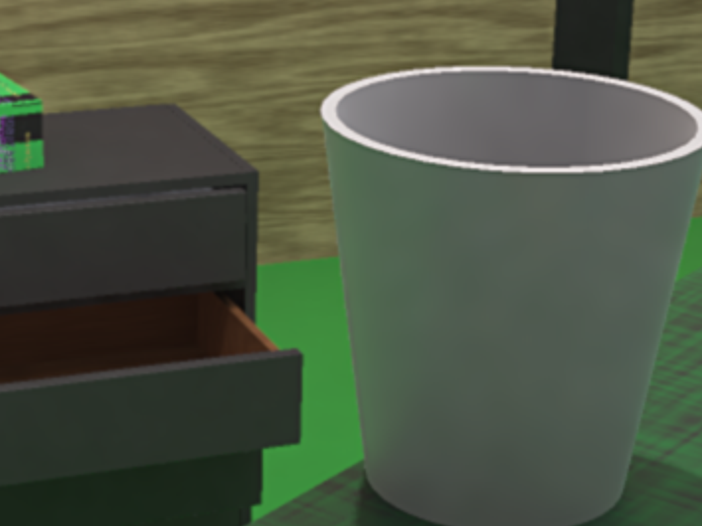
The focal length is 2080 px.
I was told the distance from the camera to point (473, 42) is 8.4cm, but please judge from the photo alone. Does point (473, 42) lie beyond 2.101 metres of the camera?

yep

